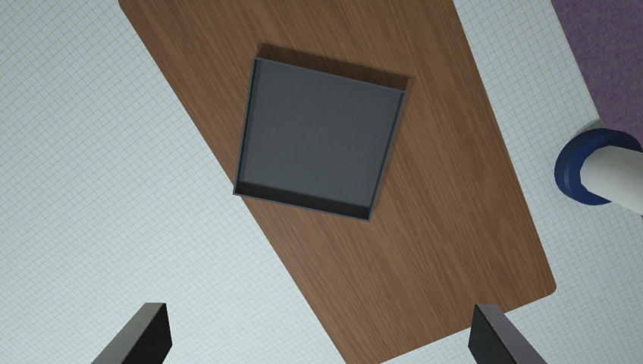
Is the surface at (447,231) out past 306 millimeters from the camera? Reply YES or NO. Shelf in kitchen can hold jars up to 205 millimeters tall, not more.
YES
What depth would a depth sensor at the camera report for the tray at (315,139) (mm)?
394
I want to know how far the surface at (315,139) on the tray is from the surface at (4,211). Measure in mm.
402
